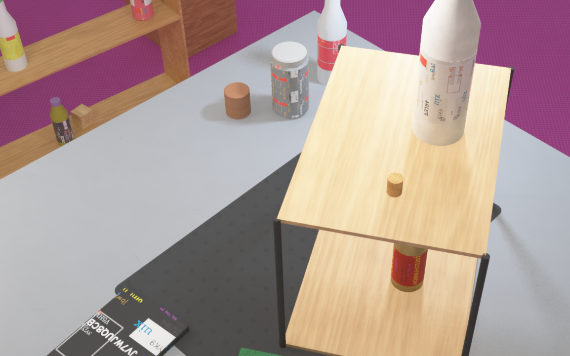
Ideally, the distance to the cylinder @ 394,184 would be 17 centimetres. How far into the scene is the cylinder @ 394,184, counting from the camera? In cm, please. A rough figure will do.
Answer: Looks like 115 centimetres.
